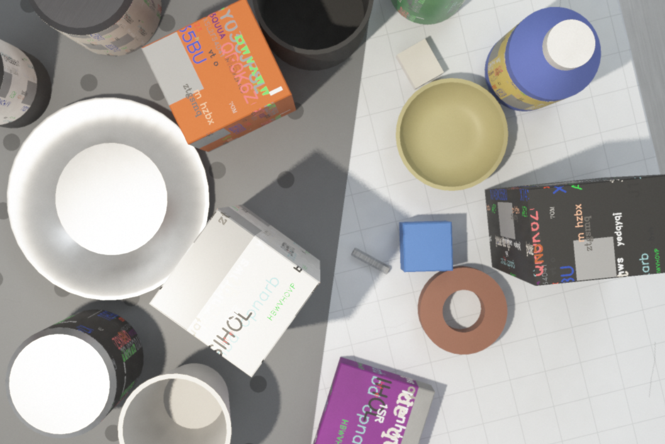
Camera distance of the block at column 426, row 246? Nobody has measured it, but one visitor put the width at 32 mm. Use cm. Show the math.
True size: about 3.8 cm
Edge pixels: (400, 247), (452, 245)
Size in the image = sqrt((452 - 400)^2 + (247 - 245)^2) = 52 px
Focal length: about 990 px
Depth = focal length * true size / size in the image = 990 * 3.8 / 52 = 72.3 cm
